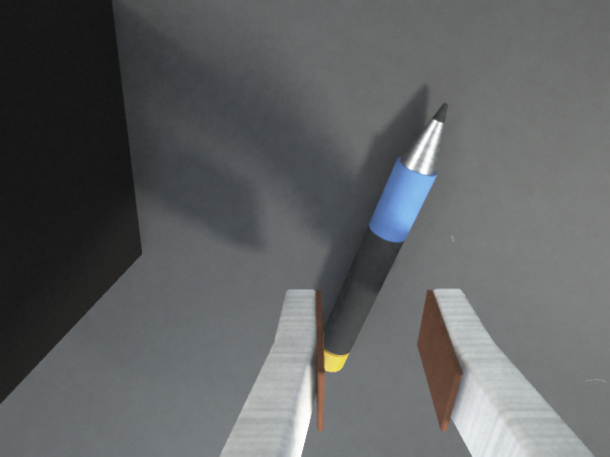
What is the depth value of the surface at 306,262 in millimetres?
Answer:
139
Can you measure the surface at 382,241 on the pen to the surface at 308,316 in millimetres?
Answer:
31
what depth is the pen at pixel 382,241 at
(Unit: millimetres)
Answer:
119
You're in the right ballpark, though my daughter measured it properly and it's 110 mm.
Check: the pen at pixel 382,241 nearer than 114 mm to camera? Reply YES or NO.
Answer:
YES
